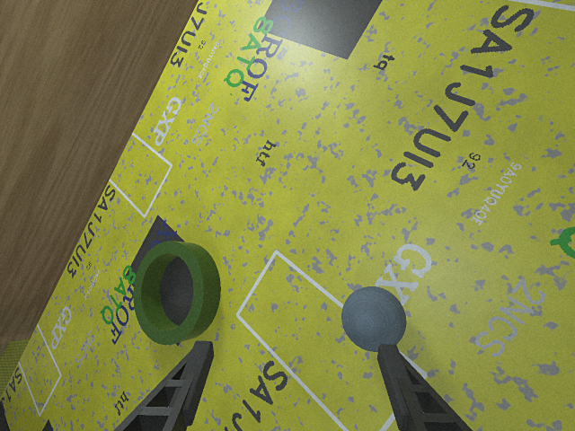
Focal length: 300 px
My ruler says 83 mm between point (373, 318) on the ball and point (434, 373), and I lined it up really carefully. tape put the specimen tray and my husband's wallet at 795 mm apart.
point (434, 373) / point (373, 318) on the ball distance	83 mm.
